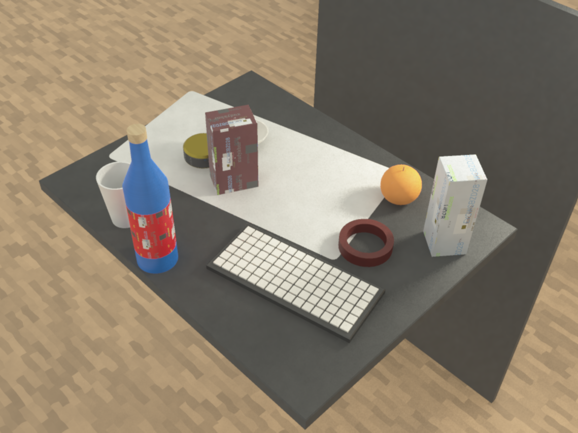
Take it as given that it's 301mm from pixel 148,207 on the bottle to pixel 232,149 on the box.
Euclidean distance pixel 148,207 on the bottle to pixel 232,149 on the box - 301mm
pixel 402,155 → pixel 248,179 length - 710mm
